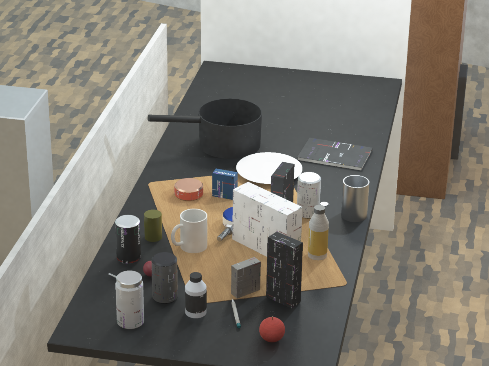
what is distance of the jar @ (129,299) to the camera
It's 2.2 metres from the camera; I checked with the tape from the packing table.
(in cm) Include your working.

Depth = 220.0 cm (given)
There's nothing to calculate: the depth is 220.0 cm.
